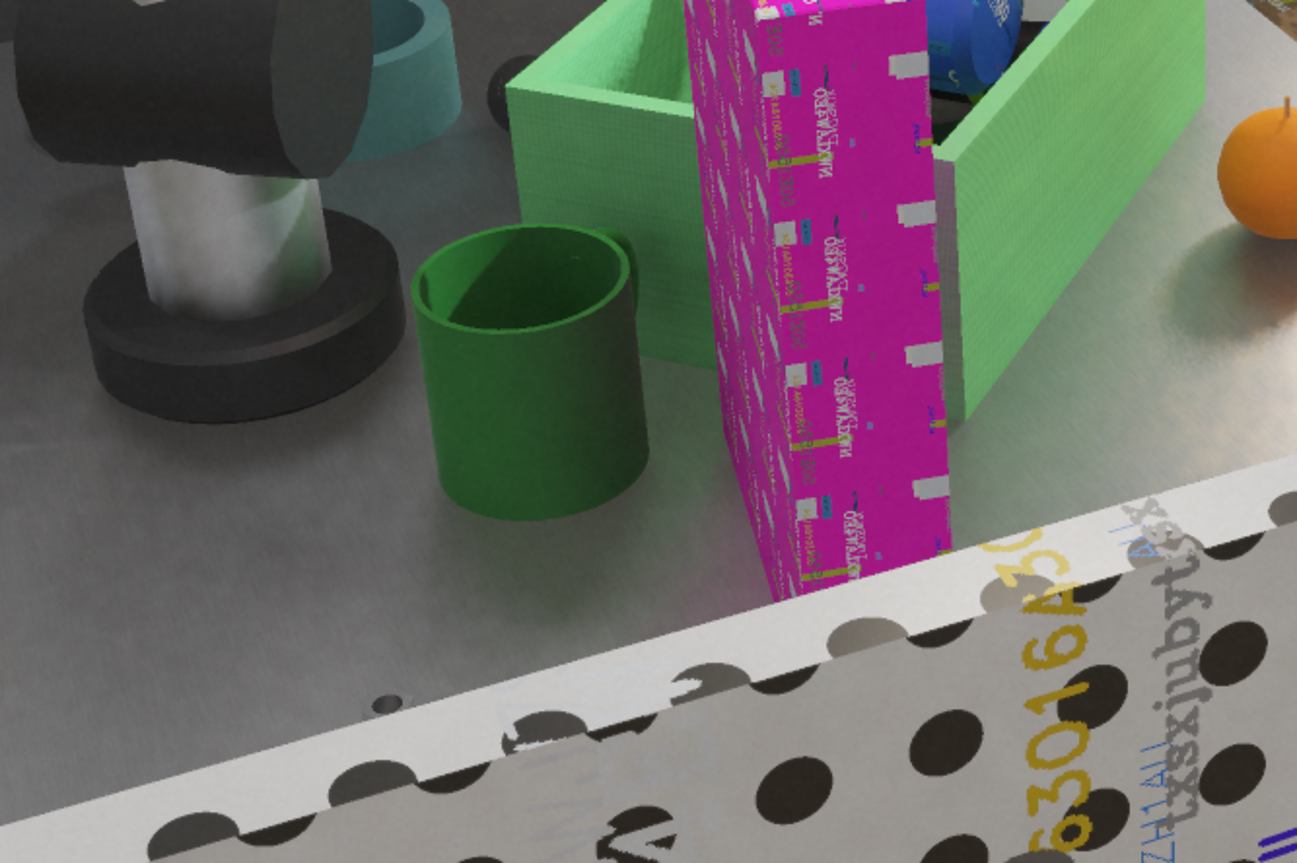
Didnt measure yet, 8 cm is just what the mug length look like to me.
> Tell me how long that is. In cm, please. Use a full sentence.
The span of the mug along its longest direction is 11.9 cm.
